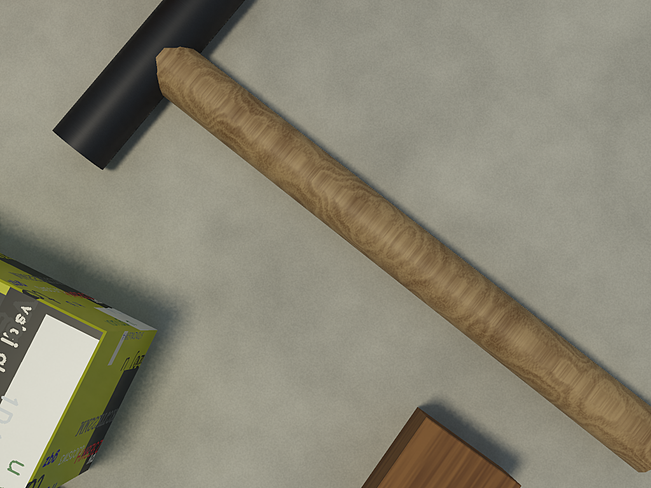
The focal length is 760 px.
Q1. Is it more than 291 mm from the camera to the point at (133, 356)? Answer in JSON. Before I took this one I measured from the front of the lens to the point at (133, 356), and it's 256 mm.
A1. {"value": false}

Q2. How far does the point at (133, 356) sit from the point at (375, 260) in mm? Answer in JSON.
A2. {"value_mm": 87}

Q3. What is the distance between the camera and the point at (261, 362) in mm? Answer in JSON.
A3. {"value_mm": 271}

